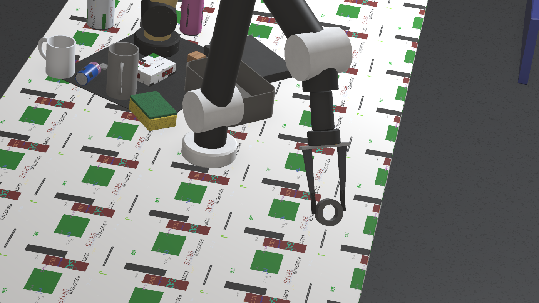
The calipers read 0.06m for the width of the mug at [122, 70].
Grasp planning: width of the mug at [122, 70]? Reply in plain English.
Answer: The answer is 0.06m.
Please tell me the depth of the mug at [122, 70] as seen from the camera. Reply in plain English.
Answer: 3.26m from the camera.
